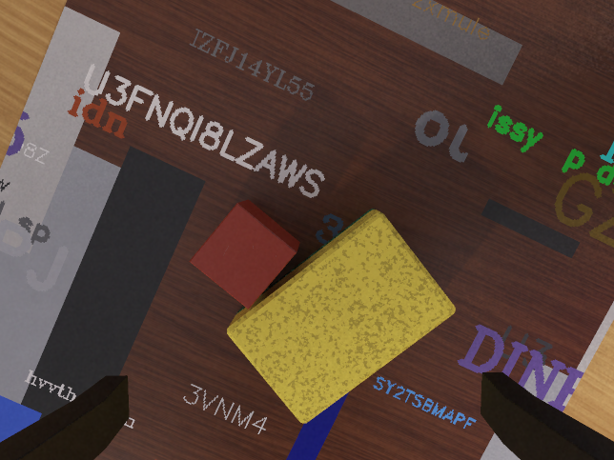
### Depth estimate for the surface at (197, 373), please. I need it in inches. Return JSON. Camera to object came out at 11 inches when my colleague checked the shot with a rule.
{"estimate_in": 11}

